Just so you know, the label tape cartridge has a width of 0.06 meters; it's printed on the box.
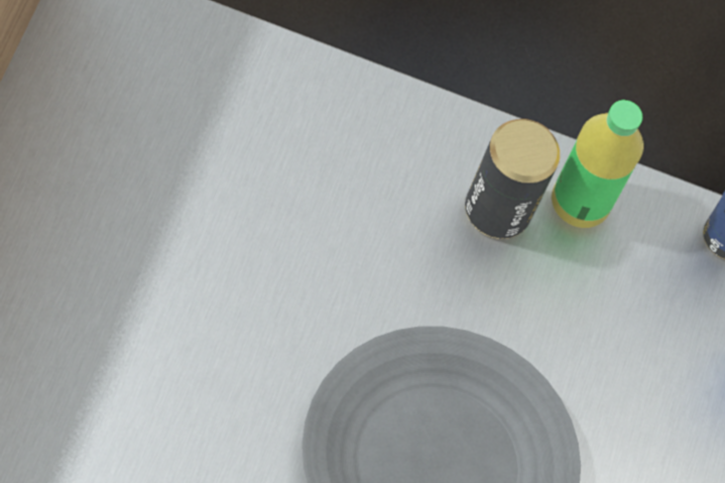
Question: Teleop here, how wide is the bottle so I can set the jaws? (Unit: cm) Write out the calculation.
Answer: Distance: about 224.4 cm
Edges: (573, 148), (629, 178)
Span in the image = sqrt((629 - 573)^2 + (178 - 148)^2) = 64 px
Focal length: about 2420 px
Real span = distance * span in the image / focal length = 224.4 * 64 / 2420 = 5.9 cm
